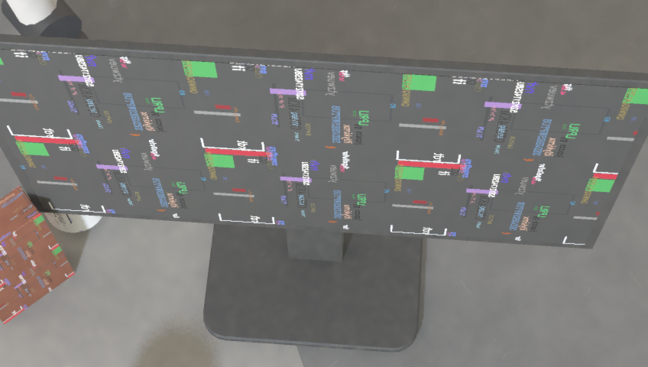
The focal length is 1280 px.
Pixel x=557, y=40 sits 1444 mm from the camera.
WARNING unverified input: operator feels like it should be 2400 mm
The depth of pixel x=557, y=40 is 1444 mm.
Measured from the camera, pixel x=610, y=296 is 1322 mm away.
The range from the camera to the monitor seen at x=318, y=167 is 1094 mm.
